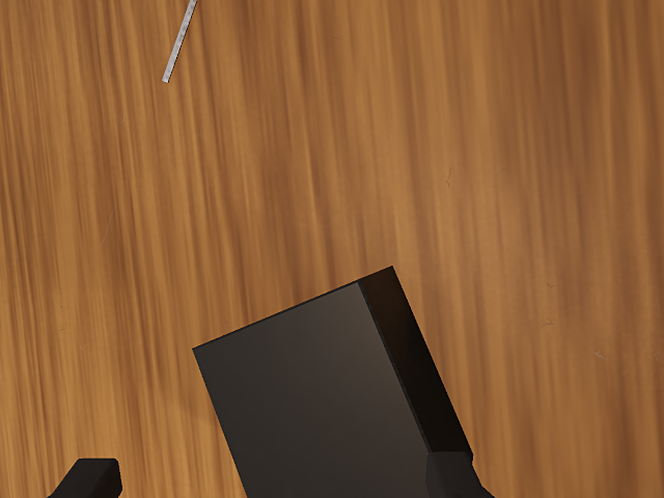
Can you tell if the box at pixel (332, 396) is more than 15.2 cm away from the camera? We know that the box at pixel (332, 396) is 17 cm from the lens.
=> yes
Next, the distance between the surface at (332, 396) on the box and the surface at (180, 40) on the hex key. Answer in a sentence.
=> Measured in 3D, the distance from the surface at (332, 396) on the box to the surface at (180, 40) on the hex key is 22.3 cm.
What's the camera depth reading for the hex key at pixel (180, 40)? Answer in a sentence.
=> The range from the camera to the hex key at pixel (180, 40) is 25.3 cm.
